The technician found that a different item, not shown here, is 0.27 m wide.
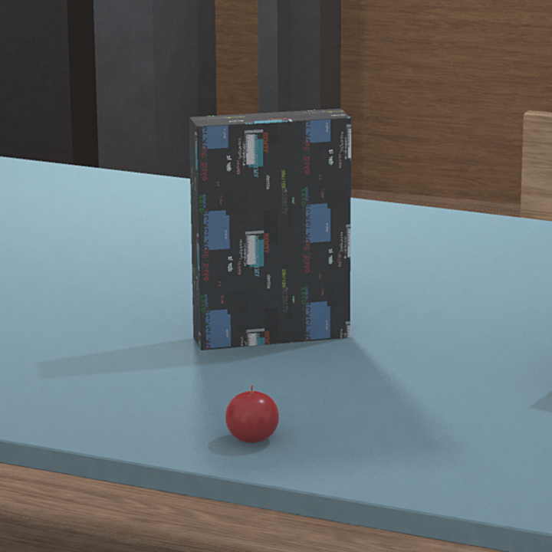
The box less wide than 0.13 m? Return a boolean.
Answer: false
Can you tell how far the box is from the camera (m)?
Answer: 2.74
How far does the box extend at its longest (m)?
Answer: 0.31
